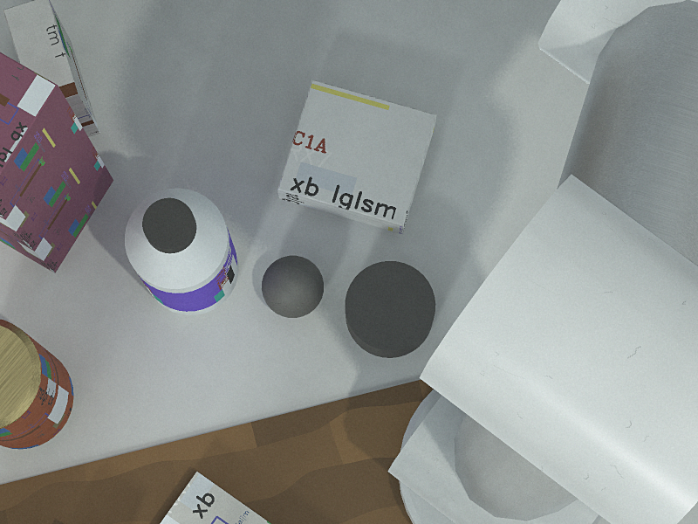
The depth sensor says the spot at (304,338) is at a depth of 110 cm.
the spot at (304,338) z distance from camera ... 110 cm.
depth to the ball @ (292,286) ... 107 cm.
